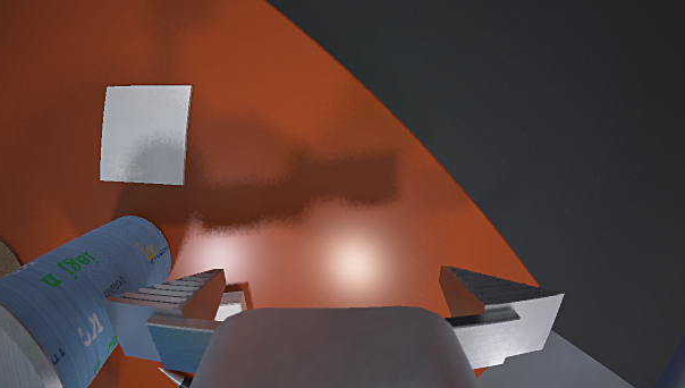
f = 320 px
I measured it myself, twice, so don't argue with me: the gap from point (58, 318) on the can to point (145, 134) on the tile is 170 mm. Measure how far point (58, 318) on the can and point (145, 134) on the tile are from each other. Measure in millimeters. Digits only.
170
